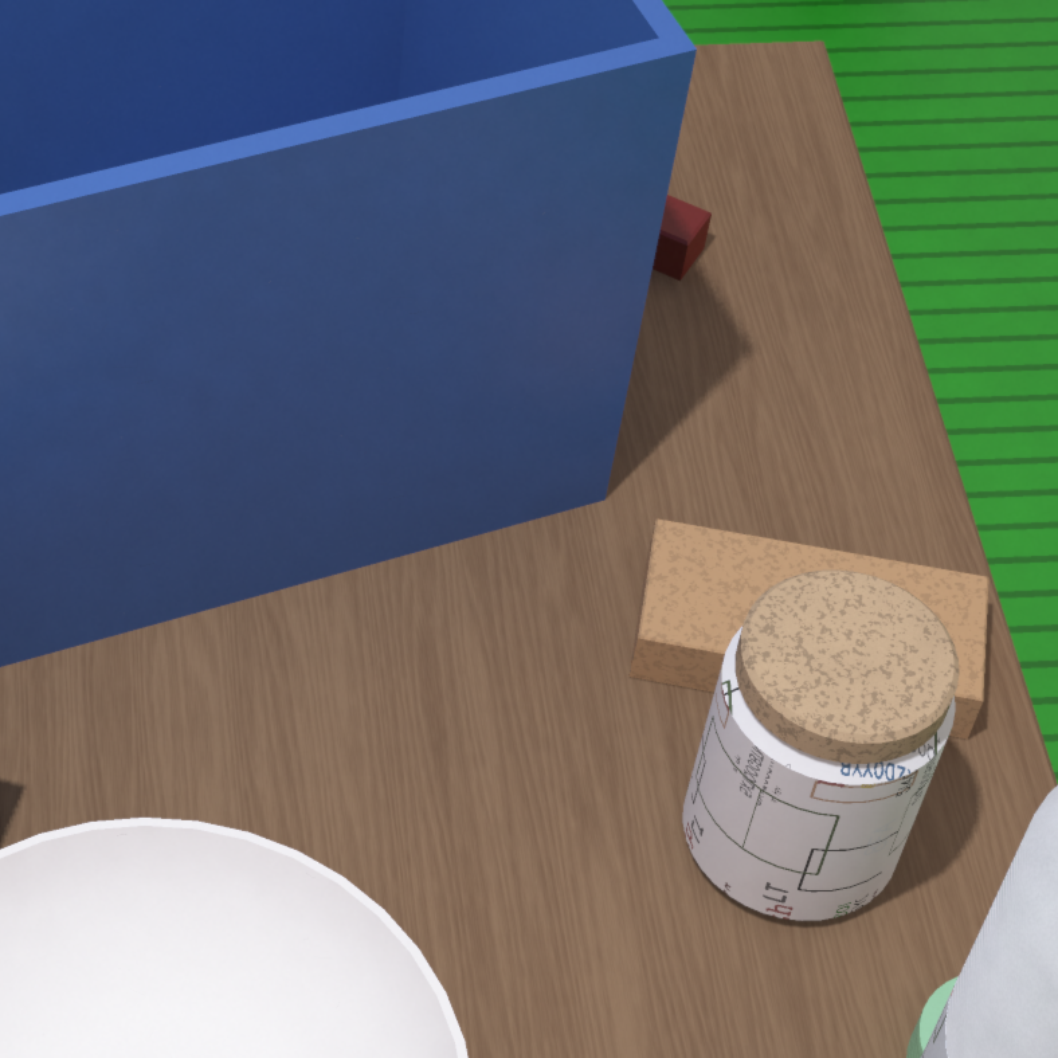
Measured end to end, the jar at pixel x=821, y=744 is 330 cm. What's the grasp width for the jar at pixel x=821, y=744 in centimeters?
Somewhere near 7.1 cm.
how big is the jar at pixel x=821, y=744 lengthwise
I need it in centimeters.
That 330 cm doesn't fit this picture. I'd estimate 11.9 cm.
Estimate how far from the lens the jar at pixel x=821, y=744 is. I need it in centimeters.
Close to 80.8 cm.
